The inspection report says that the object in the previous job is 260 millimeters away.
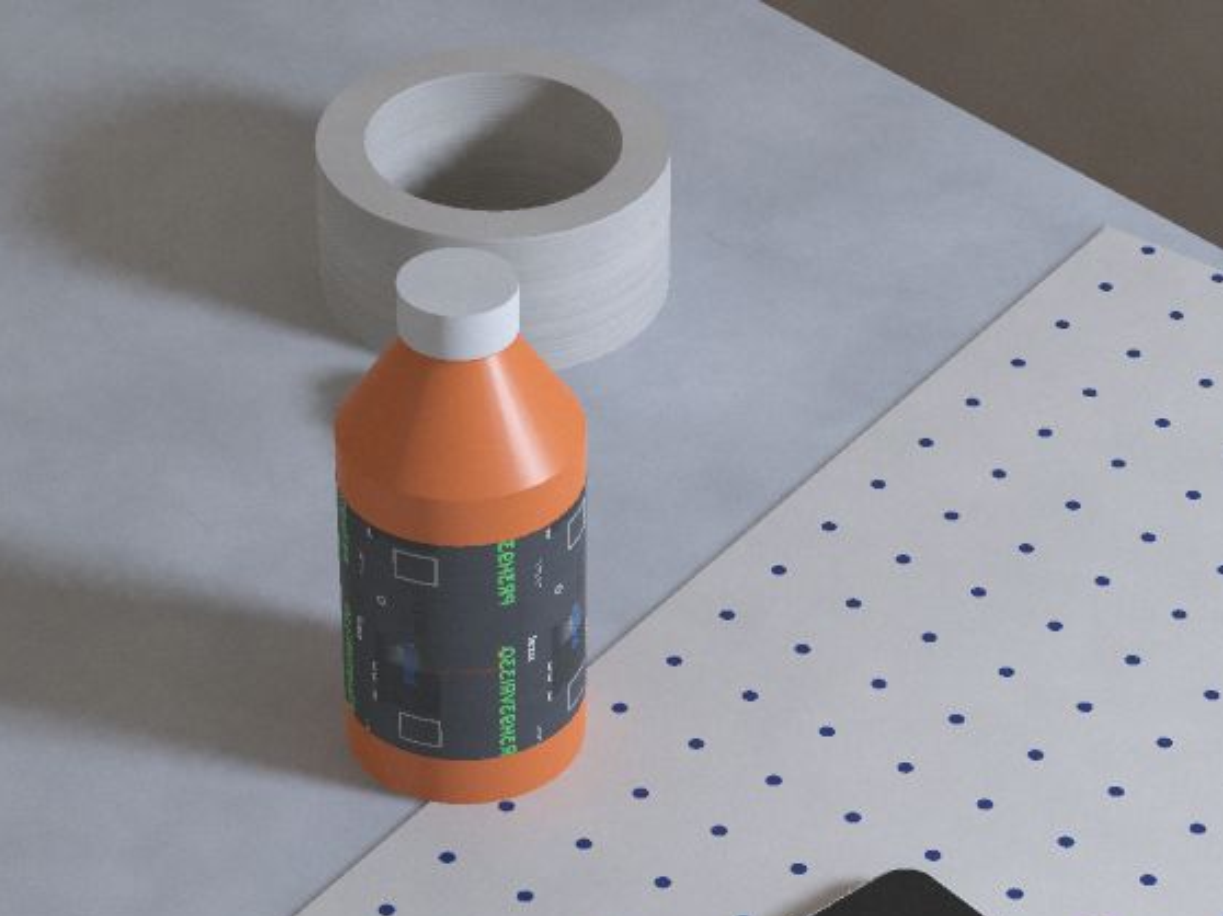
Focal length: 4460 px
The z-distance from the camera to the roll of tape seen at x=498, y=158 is 1362 millimeters.
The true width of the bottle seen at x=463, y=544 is 62 millimeters.
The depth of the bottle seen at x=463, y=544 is 1103 millimeters.
